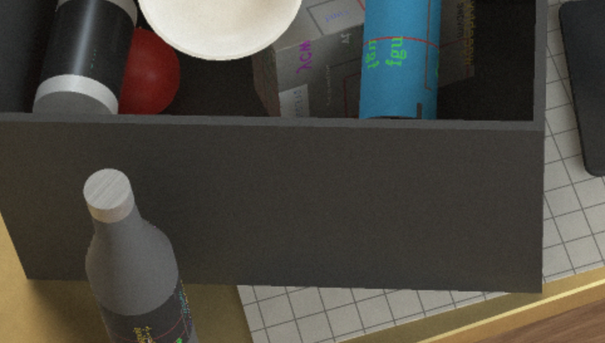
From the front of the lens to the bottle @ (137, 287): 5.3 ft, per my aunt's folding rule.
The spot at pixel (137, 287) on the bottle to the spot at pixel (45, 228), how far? 0.5 ft
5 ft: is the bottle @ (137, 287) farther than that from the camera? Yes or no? yes
